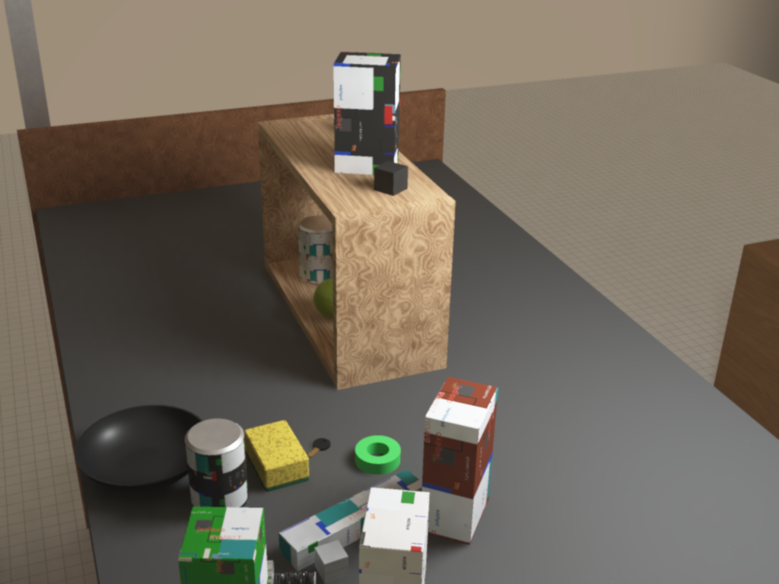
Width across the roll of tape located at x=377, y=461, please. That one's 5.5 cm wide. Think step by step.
True size = 5.5 cm (given)
Answer: 5.5 cm
